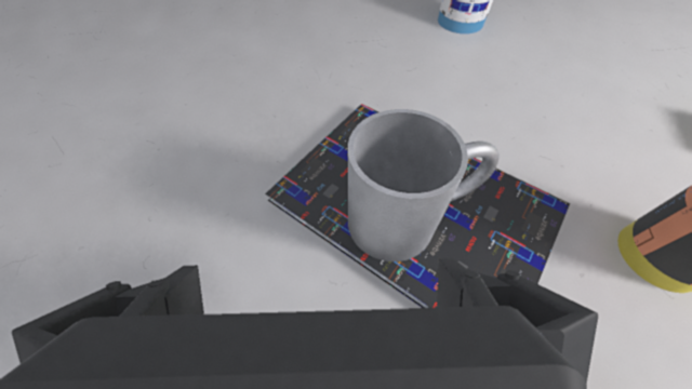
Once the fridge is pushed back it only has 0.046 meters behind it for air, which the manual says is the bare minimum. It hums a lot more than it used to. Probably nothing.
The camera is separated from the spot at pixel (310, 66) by 0.37 meters.
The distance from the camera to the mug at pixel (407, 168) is 0.23 meters.
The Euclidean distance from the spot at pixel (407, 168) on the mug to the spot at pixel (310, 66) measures 0.21 meters.
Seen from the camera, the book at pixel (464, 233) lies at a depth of 0.23 meters.
